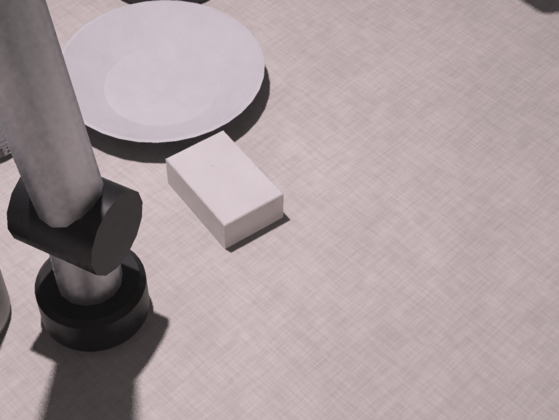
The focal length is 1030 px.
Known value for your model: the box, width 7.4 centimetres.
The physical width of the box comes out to 7.4 centimetres.
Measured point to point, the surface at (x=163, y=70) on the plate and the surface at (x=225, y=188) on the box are 21.2 centimetres apart.
